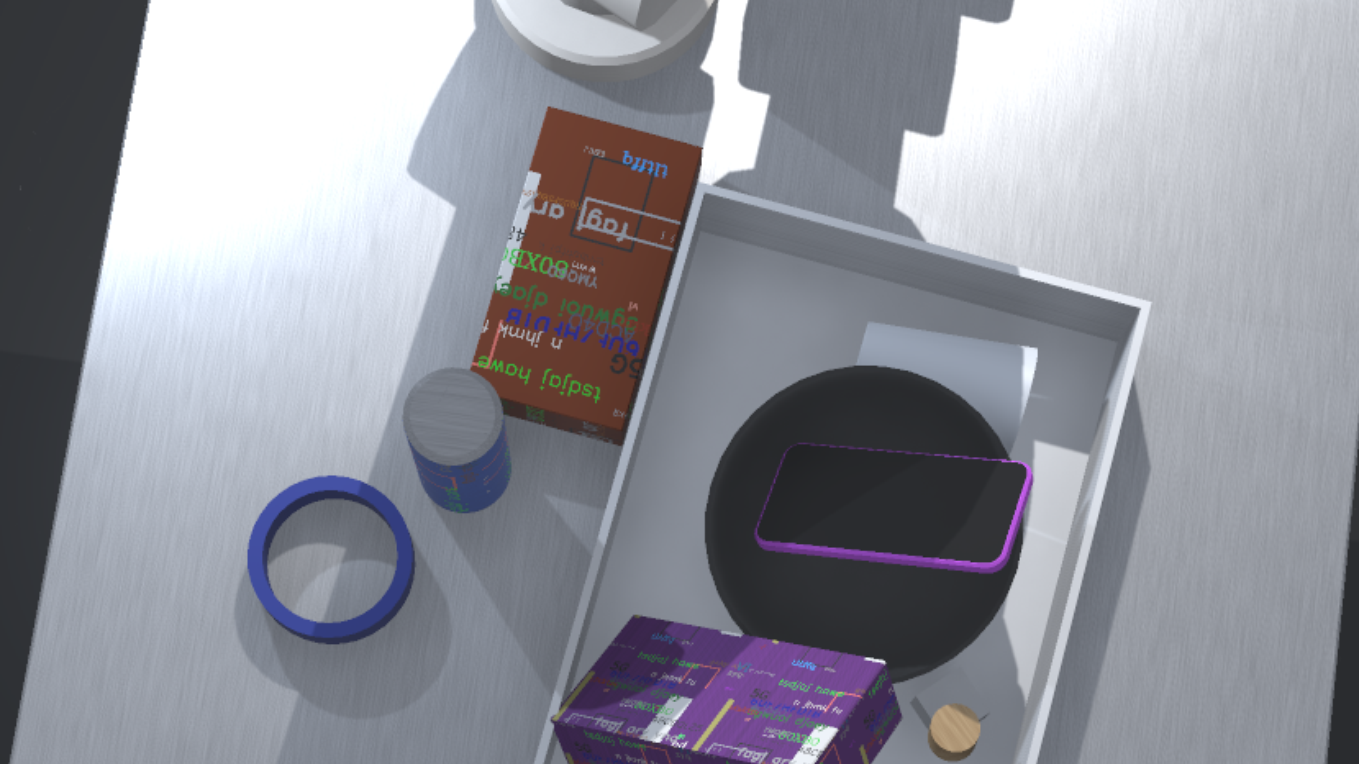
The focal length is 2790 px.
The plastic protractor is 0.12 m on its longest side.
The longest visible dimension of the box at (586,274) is 0.18 m.
